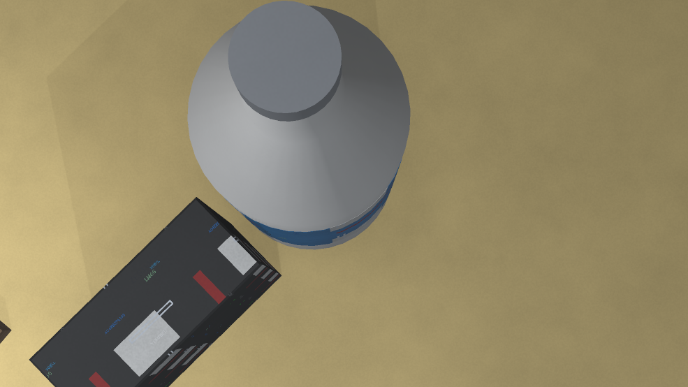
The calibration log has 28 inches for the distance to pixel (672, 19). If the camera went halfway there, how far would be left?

14 inches

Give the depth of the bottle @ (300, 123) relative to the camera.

16.8 inches

